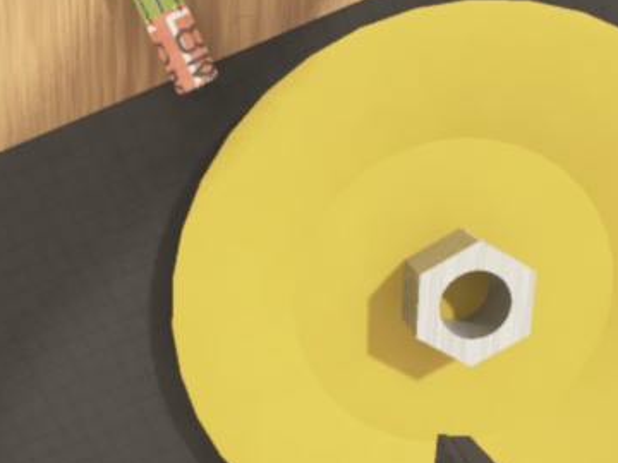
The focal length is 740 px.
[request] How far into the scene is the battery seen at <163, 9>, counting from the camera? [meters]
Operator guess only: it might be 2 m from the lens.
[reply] 0.231 m
